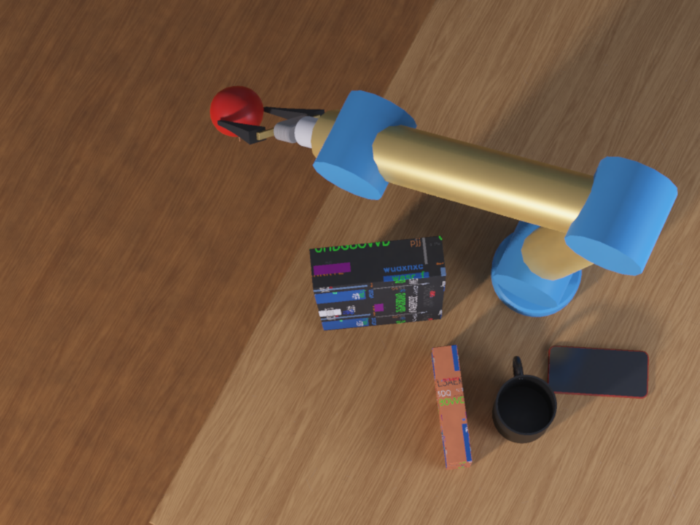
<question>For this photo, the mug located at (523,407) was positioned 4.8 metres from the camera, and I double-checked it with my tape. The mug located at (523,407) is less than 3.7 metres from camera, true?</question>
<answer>no</answer>
